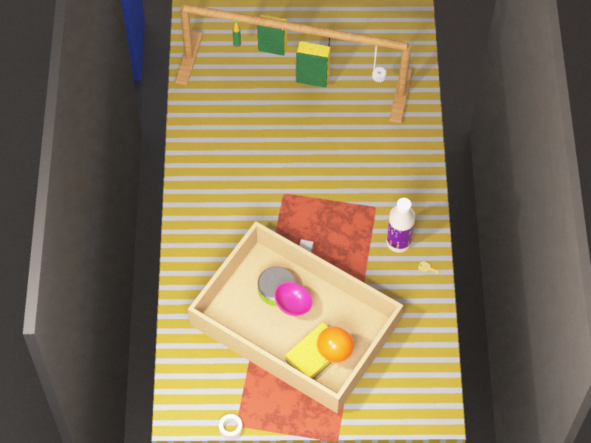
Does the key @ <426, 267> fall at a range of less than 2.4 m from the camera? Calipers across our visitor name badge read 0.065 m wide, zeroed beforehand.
no
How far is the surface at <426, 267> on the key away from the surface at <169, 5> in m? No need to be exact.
roughly 1.8 m
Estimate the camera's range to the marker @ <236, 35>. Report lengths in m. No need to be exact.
roughly 3.3 m
